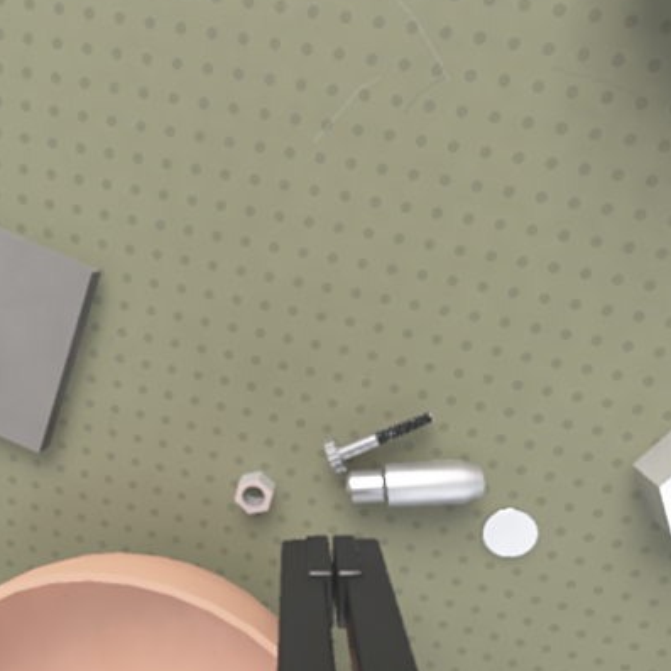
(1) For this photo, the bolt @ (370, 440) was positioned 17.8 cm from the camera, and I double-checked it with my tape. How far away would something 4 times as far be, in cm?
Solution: 71.2 cm
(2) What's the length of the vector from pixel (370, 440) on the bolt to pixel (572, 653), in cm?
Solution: 11.9 cm
